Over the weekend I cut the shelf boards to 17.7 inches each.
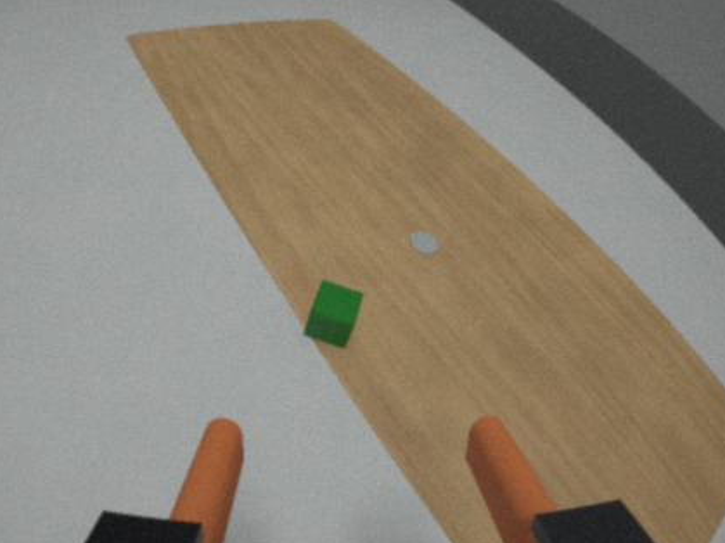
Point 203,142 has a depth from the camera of 14.7 inches.
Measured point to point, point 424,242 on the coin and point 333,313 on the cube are 4.6 inches apart.
